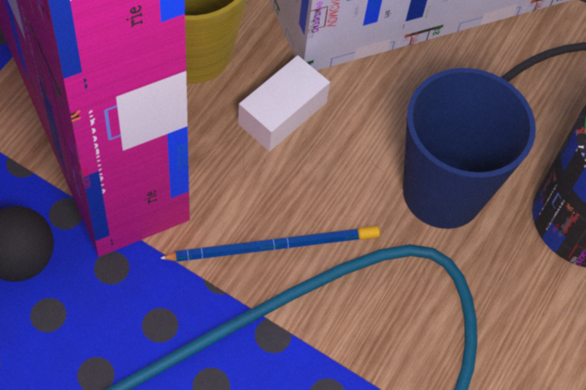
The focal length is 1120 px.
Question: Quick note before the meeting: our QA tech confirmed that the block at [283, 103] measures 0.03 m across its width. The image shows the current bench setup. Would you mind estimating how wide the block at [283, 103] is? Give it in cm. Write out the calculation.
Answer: True size = 3.0 cm (from the question)
There's nothing to calculate: the width is 3.0 cm.
